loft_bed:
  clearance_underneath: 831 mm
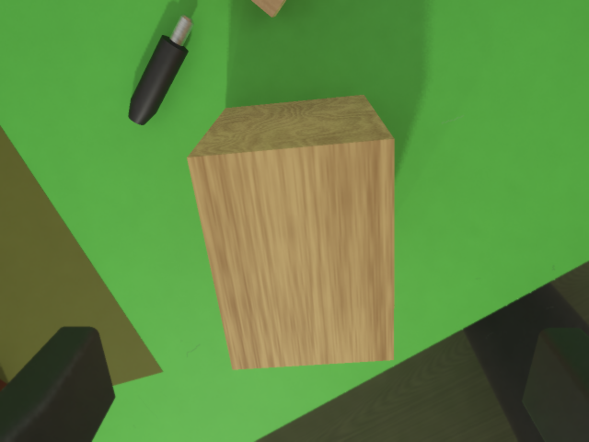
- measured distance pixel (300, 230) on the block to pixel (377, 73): 82 mm
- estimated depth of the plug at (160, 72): 167 mm
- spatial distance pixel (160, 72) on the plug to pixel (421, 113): 106 mm
